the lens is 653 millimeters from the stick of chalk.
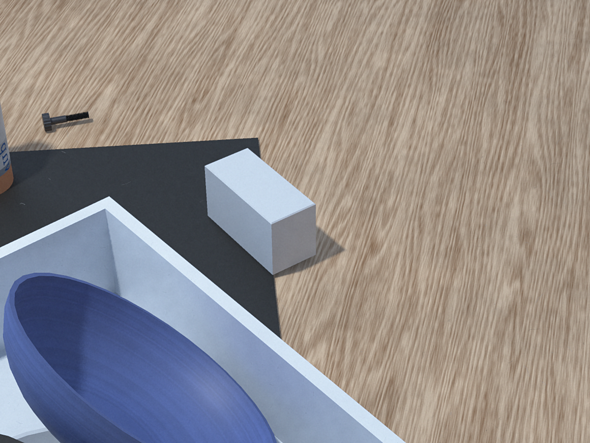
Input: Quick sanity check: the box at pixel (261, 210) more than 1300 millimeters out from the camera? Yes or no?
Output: no
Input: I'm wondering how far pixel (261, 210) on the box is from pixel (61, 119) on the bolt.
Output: 243 millimeters
